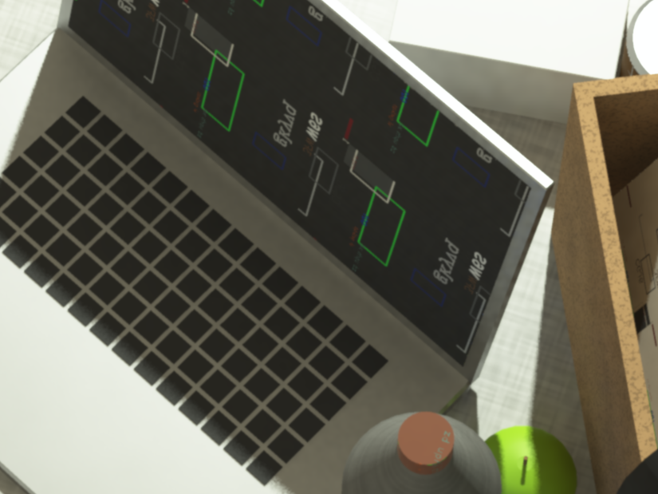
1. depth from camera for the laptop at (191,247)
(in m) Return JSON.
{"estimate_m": 2.48}
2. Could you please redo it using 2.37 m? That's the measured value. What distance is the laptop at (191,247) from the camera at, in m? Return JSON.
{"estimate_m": 2.37}
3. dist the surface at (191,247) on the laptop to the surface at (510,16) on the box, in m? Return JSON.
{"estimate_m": 0.23}
